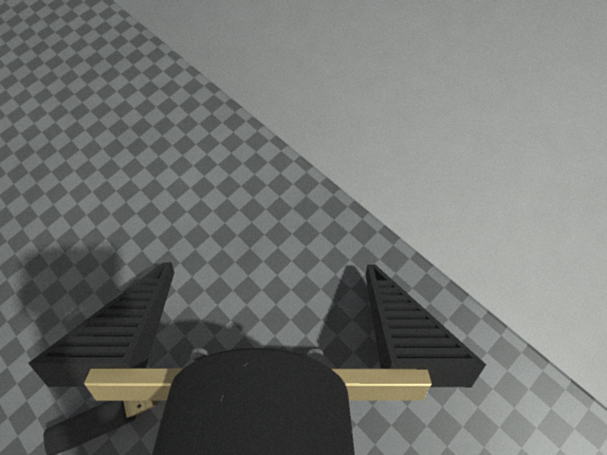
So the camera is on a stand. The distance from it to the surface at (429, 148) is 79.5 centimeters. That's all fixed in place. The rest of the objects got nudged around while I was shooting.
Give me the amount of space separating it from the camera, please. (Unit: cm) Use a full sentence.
The surface at (429, 148) has a depth from the camera of 79.5 centimeters.
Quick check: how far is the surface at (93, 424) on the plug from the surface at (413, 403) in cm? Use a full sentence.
Measured point to point, the surface at (93, 424) on the plug and the surface at (413, 403) are 9.9 centimeters apart.
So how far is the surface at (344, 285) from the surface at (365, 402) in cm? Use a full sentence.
Taking depth into account, the surface at (344, 285) and the surface at (365, 402) are 3.7 centimeters apart.
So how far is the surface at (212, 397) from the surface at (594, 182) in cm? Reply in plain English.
Straight-line distance, the surface at (212, 397) to the surface at (594, 182): 89.9 centimeters.
